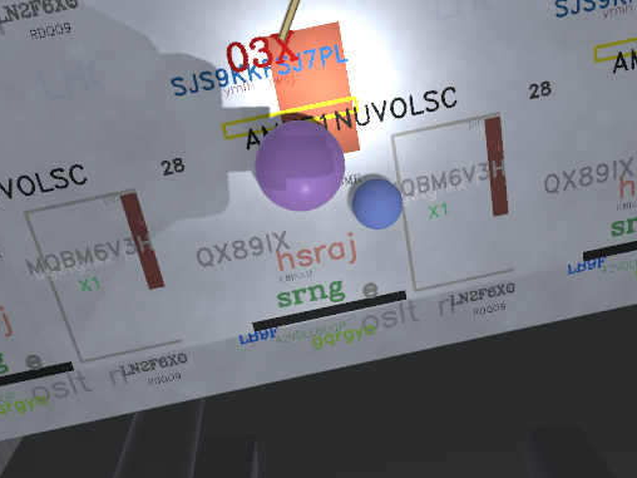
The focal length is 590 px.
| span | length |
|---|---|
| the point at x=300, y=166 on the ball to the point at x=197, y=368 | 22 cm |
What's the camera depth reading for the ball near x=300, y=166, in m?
0.4
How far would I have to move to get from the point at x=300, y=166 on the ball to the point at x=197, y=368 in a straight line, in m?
0.22
